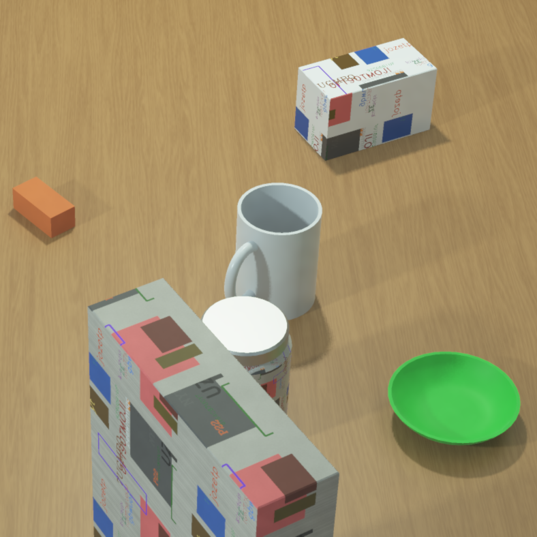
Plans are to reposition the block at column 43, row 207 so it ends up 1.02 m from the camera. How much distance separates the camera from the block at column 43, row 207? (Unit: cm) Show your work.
True size ≈ 3.6 cm
Opposite edges: (32, 221), (55, 192)
Apparent size = √((55 − 32)² + (221 − 192)²) = 37 px
Focal length ≈ 1790 px
Depth = focal length × true size ÷ apparent size = 1790 × 3.6 ÷ 37 = 174.2 cm
